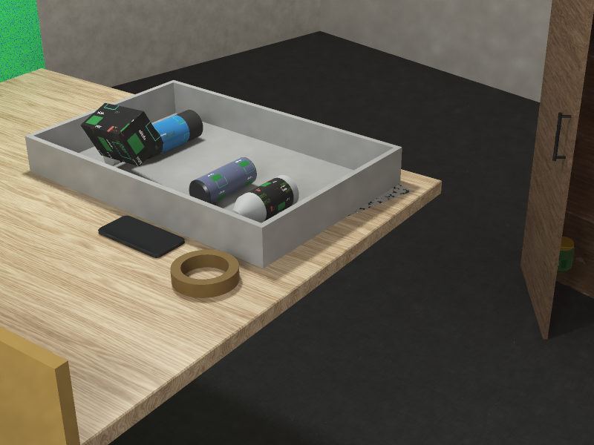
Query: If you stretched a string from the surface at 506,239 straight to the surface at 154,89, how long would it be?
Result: I'd say 1.86 metres.
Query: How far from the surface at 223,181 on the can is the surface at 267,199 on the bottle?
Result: Roughly 0.12 metres in a straight line.
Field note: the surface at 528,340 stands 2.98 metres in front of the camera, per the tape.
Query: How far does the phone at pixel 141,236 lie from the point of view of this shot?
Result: The camera is 1.63 metres from the phone at pixel 141,236.
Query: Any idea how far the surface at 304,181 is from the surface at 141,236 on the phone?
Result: 0.35 metres
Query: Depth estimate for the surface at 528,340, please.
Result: Depth: 2.98 metres.
